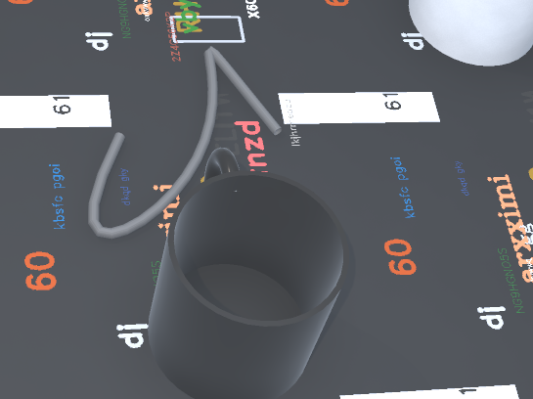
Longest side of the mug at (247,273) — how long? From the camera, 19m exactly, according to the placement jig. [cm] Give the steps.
19m can't be right, so I'll go by the picture.
Distance from the camera ≈ 67.1 cm
Edges: (190, 395), (290, 179)
Size in the image = √((290 - 190)² + (395 - 179)²) = 238 px
Focal length ≈ 1280 px
Real size = distance from the camera · size in the image / focal length = 67.1 · 238 / 1280 = 12.5 cm
